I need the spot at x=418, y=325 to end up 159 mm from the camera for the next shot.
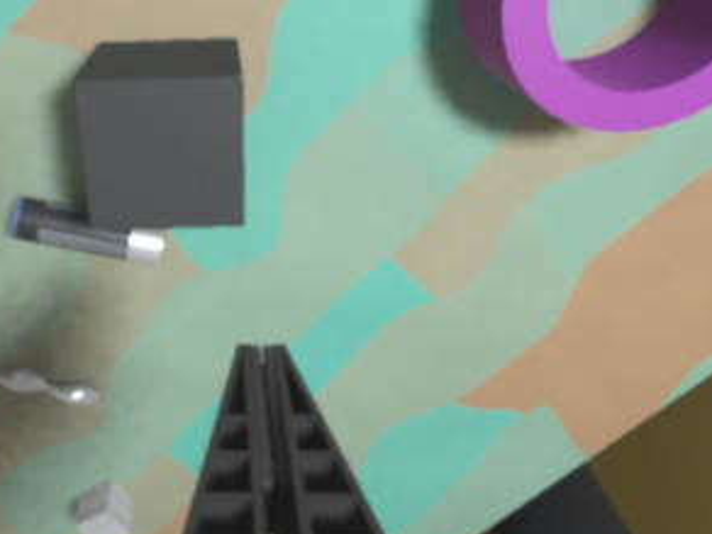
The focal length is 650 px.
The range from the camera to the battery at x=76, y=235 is 281 mm.
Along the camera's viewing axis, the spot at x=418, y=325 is 372 mm out.
